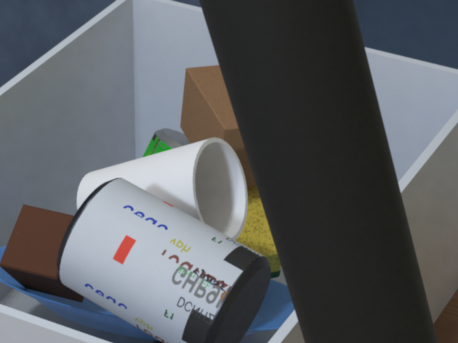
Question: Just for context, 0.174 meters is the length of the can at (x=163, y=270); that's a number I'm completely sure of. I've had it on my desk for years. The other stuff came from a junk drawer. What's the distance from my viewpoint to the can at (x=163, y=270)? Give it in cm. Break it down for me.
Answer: True size = 17.4 cm, as given
Endpoints: (73, 217), (252, 322)
Size in pixels = √((252 - 73)² + (322 - 217)²) = 208 px
Focal length ≈ 1580 px
Distance from the camera = focal length · true size / size in pixels = 1580 · 17.4 / 208 = 132.2 cm
